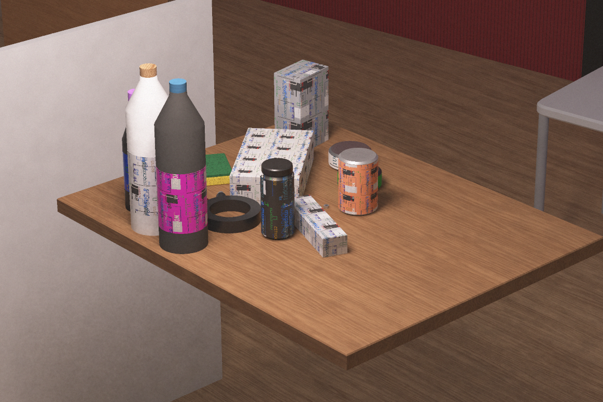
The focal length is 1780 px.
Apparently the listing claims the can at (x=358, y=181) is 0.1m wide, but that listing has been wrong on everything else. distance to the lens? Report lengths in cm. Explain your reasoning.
Actual size ≈ 7.3 cm
Endpoints: (338, 182), (377, 182)
Size in the image = 377 - 338 = 39 px
Depth = focal length · actual size / size in the image = 1780 · 7.3 / 39 = 333.2 cm
